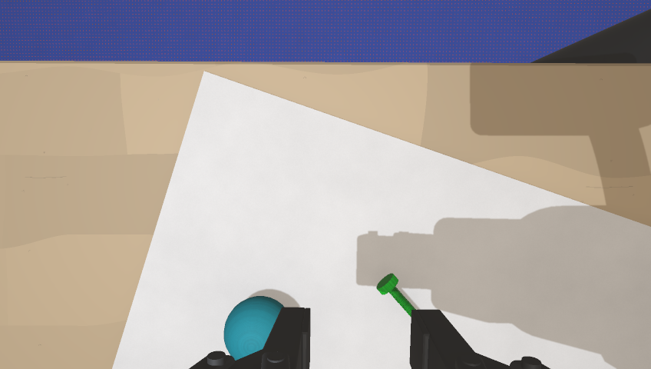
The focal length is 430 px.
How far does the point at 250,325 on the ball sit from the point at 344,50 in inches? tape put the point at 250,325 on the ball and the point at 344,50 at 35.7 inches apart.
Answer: 35.7 inches.
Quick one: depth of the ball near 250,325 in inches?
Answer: 9.1 inches.
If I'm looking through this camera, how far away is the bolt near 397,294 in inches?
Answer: 10 inches.
